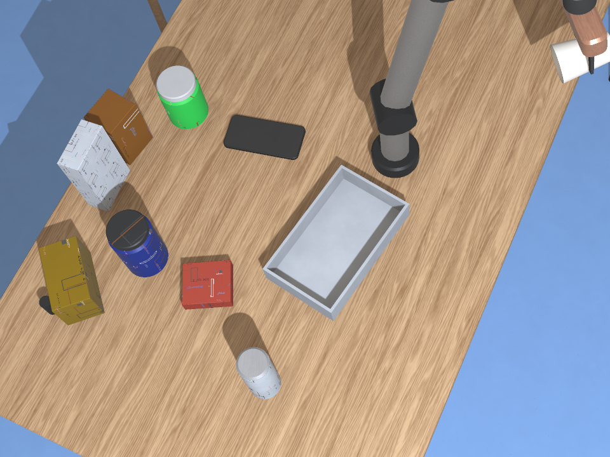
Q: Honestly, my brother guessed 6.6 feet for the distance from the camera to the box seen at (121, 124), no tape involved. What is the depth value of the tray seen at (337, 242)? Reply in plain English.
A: About 5.3 feet.
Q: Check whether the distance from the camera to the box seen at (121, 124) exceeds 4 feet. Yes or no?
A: Yes
